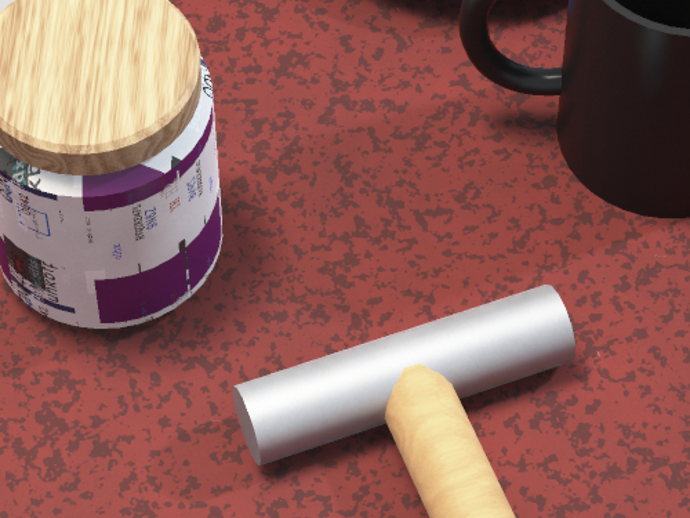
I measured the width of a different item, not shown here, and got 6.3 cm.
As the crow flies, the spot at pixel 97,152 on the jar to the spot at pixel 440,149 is 16.6 cm.
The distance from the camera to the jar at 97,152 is 80.3 cm.
